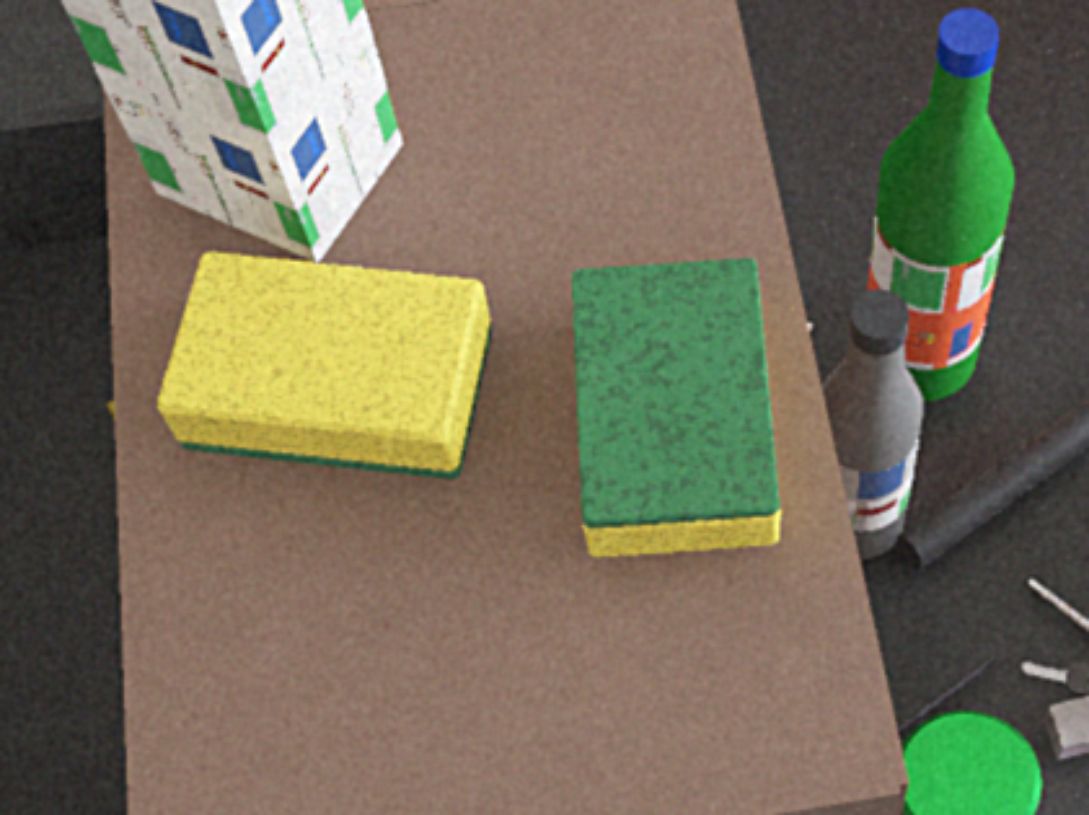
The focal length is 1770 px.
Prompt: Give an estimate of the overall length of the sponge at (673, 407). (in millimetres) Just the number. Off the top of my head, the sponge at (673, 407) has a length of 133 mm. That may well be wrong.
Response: 107

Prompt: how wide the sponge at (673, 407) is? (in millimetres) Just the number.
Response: 67

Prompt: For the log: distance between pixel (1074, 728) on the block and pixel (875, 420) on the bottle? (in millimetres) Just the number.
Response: 224

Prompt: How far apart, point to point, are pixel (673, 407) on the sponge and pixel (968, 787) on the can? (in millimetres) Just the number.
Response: 453

